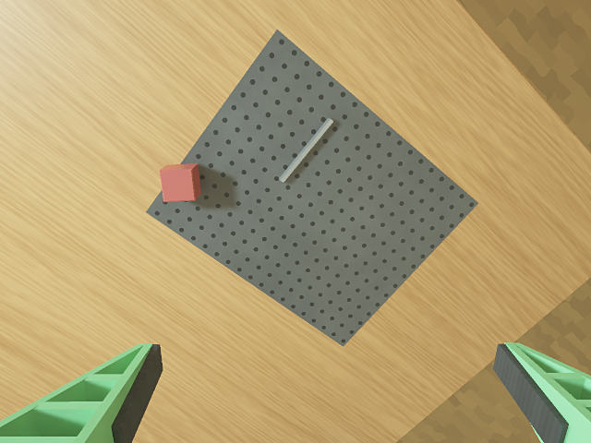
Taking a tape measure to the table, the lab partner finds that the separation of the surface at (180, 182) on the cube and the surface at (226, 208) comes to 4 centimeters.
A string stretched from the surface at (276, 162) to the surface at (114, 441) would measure 23 centimeters.
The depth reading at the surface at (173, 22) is 25 centimeters.
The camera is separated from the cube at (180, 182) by 26 centimeters.
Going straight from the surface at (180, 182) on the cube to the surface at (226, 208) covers 4 centimeters.
